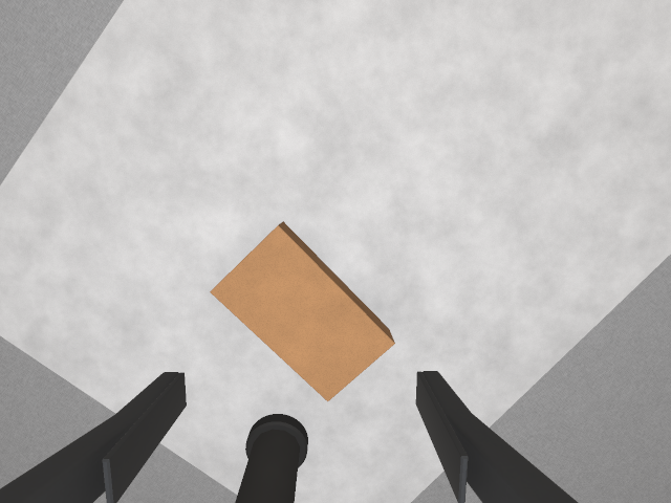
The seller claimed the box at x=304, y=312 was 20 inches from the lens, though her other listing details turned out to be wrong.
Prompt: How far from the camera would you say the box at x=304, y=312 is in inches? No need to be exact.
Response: 16 inches

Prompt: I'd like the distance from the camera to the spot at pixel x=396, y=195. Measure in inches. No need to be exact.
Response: 17 inches

